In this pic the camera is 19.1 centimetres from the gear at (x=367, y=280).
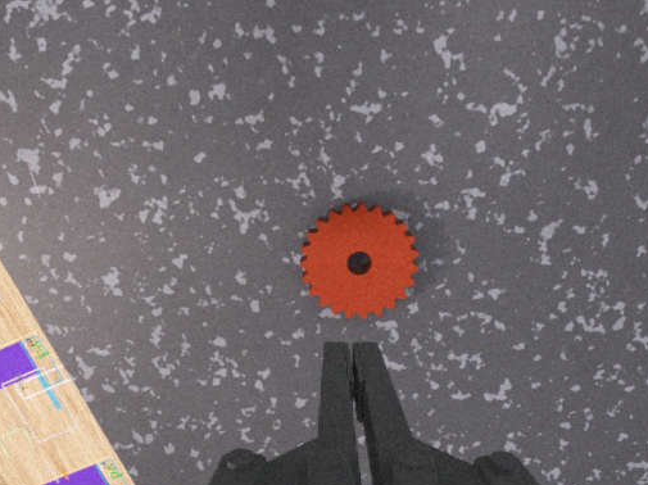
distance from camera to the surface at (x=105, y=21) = 17.9 centimetres
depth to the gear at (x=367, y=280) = 19.1 centimetres
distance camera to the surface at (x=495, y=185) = 19.3 centimetres
